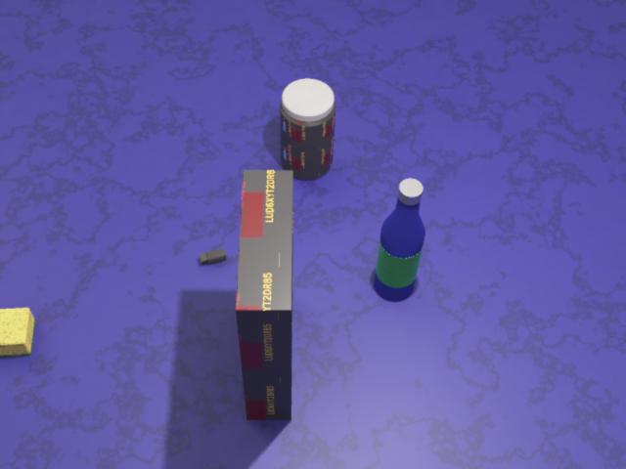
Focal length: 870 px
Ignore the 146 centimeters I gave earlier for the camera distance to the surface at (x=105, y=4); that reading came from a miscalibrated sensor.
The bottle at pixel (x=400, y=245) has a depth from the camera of 116 centimeters.
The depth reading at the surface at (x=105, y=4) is 165 centimeters.
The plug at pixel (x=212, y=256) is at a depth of 130 centimeters.
